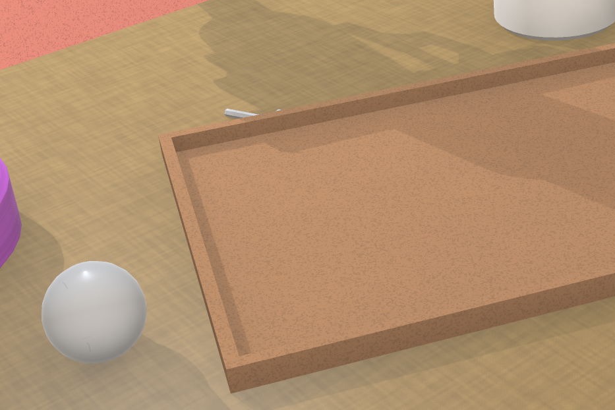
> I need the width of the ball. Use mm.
42 mm
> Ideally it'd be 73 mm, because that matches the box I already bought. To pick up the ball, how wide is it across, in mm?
42 mm
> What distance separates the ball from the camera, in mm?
495 mm
